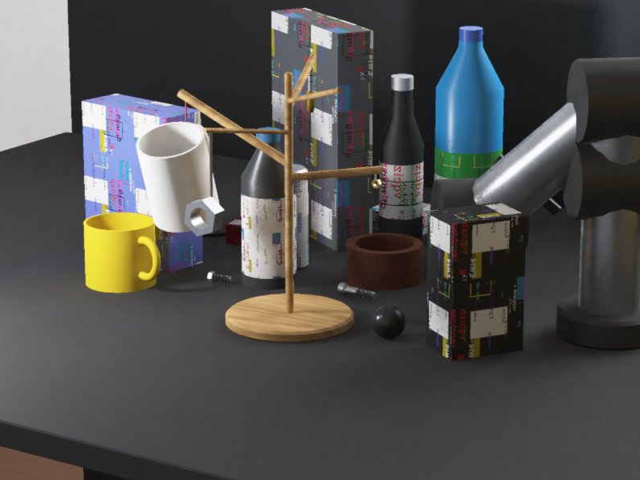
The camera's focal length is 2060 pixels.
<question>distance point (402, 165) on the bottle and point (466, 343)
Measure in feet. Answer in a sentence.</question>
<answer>Between point (402, 165) on the bottle and point (466, 343), the distance is 1.5 feet.</answer>
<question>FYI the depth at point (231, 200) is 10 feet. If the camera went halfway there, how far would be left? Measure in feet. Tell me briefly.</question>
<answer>Going by the figure you gave, it's 5 feet.</answer>
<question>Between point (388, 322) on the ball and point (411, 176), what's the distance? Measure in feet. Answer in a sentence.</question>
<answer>The segment joining point (388, 322) on the ball and point (411, 176) has a length of 1.4 feet.</answer>
